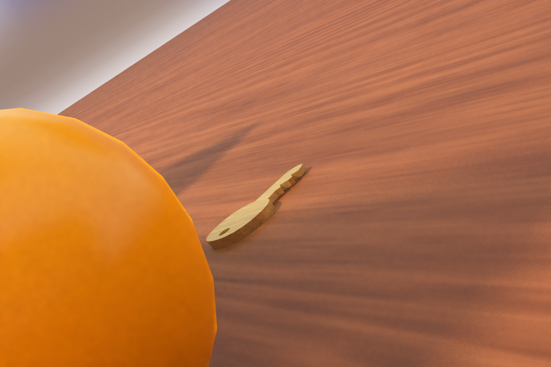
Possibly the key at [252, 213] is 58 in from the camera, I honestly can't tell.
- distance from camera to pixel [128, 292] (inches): 5.2
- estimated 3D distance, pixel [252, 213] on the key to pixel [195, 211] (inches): 2.9
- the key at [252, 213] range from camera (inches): 10.5
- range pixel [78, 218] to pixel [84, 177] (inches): 0.3
